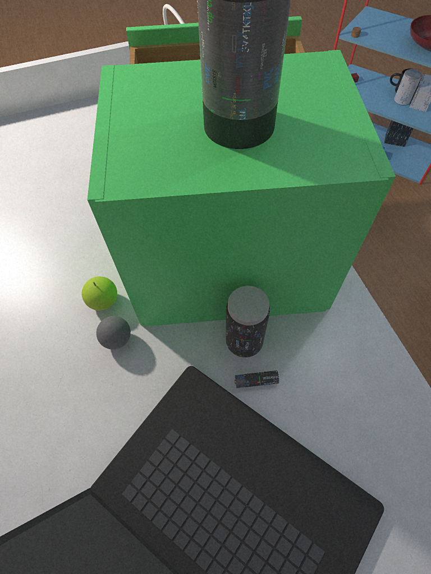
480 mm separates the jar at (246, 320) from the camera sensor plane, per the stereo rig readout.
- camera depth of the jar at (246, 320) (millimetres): 480
